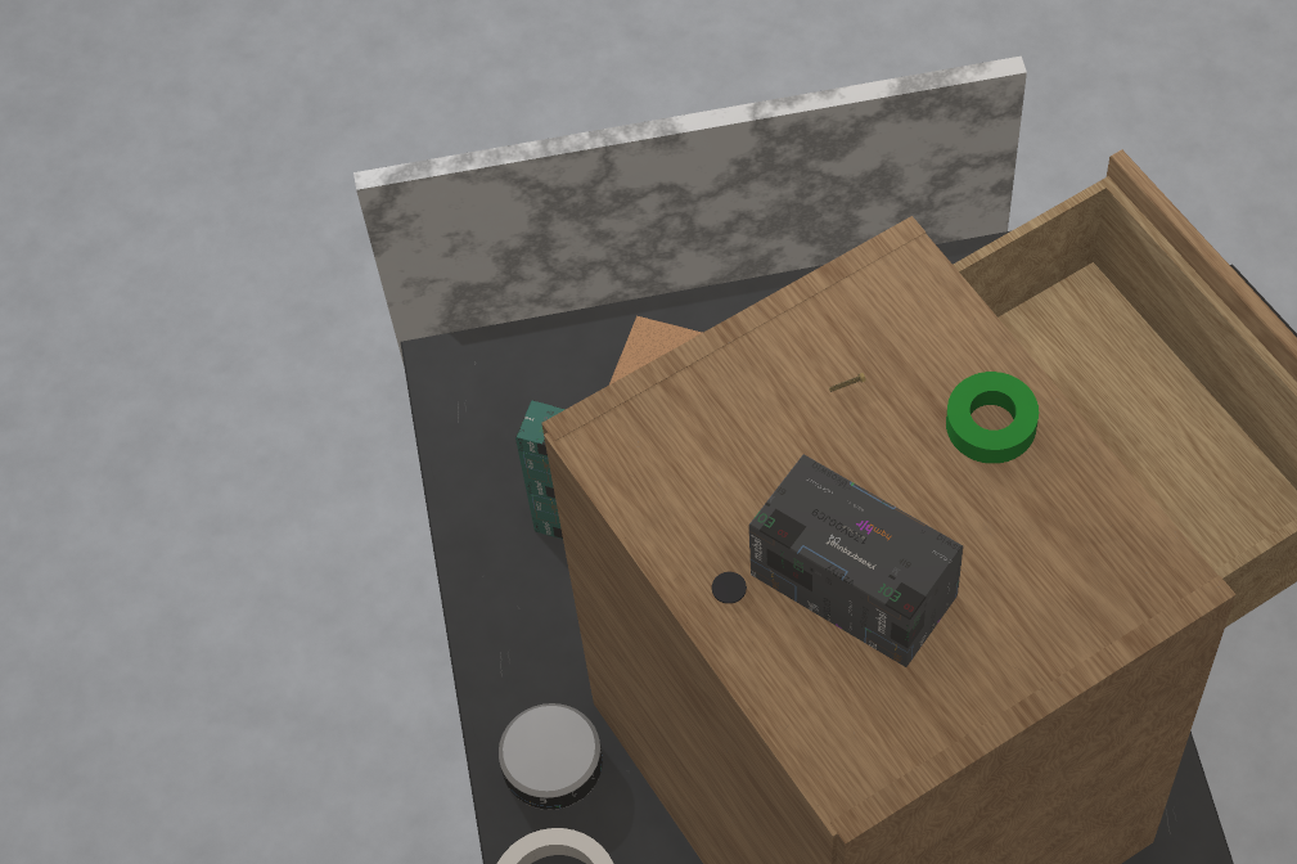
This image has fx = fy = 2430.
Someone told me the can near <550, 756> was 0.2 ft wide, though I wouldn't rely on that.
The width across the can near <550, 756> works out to 0.3 ft.
